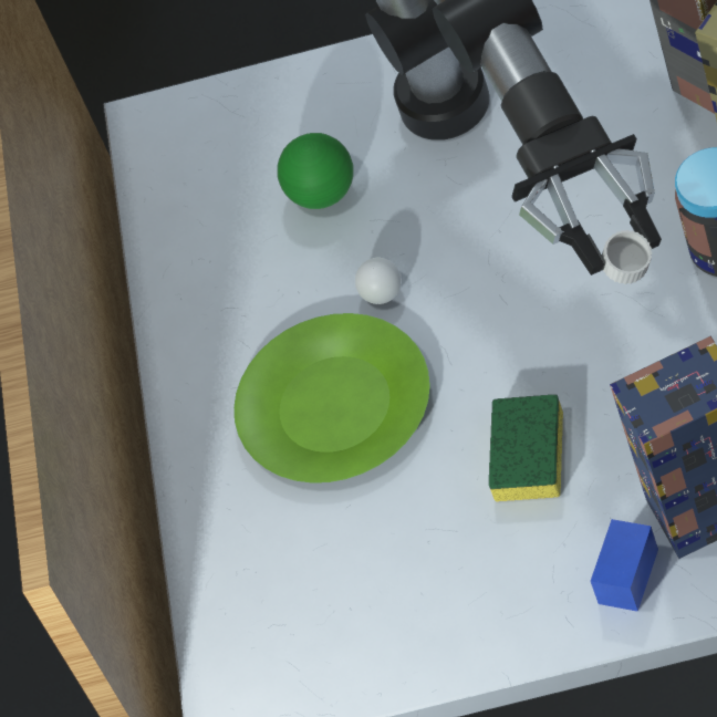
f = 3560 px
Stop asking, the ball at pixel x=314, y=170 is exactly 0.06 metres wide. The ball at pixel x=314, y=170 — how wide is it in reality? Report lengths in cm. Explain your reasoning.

True size = 6.0 cm (given)
No estimate is needed, so the answer is 6.0 cm.
